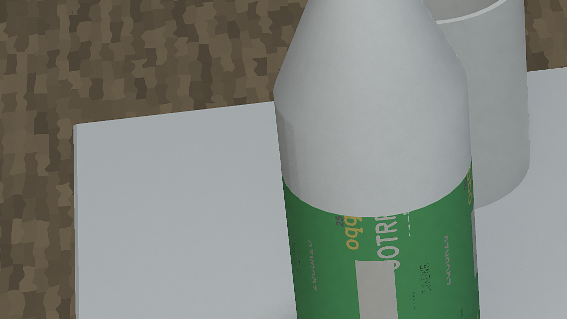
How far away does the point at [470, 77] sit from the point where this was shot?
about 115 cm

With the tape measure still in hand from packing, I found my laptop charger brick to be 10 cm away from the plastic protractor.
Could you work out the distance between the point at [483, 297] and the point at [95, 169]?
about 23 cm

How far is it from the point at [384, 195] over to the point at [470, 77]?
about 23 cm

